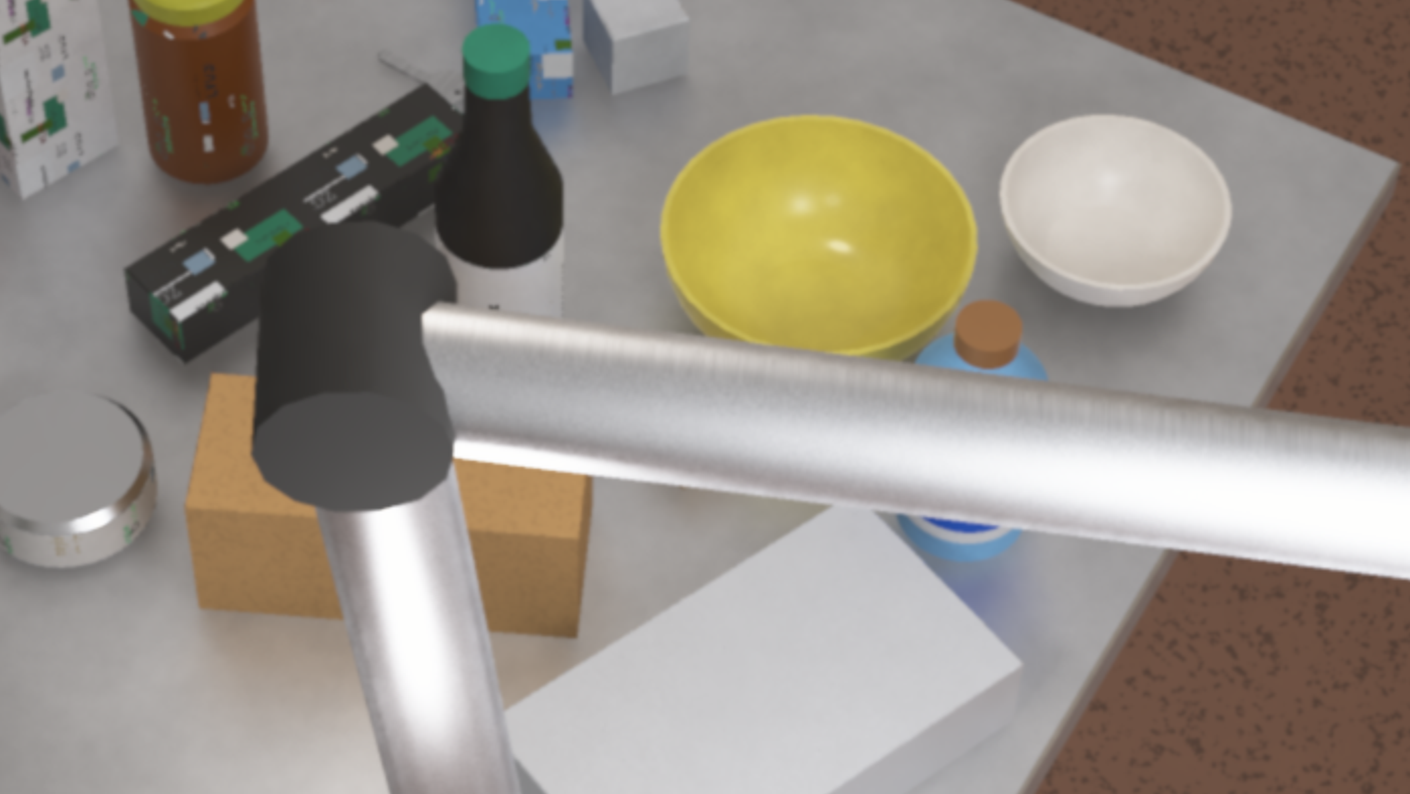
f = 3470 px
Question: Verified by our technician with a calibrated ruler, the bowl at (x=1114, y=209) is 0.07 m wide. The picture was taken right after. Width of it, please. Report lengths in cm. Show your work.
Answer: Actual span ≈ 7.0 cm (your figure)
There's nothing to calculate: the width is 7.0 cm.
